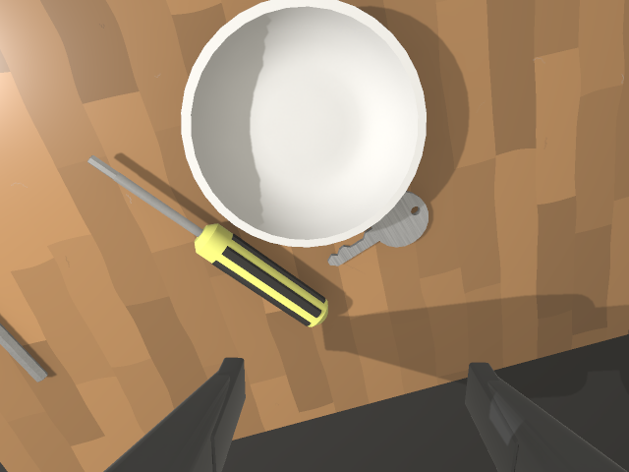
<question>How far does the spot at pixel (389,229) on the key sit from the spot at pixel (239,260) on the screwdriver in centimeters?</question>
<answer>About 6.4 centimetres.</answer>
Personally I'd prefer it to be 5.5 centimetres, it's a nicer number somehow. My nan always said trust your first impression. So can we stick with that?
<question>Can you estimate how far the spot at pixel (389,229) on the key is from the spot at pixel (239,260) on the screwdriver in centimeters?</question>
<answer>Around 6.4 centimetres, point to point.</answer>
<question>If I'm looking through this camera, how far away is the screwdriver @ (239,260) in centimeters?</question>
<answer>Looks like 16.1 centimetres.</answer>
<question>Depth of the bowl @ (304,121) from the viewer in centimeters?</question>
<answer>I'd estimate 15.4 centimetres.</answer>
